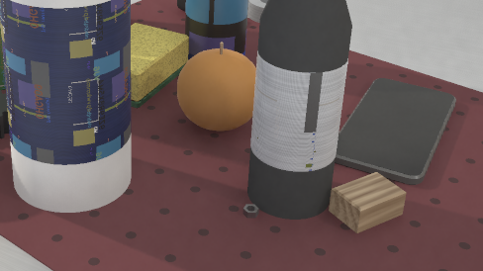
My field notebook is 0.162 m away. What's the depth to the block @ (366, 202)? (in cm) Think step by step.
Physical size: about 4.9 cm
Edge pixels: (335, 214), (400, 188)
Size in pixels = sqrt((400 - 335)^2 + (214 - 188)^2) = 70 px
Focal length: about 760 px
Distance from the camera = focal length * physical size / size in pixels = 760 * 4.9 / 70 = 53.2 cm
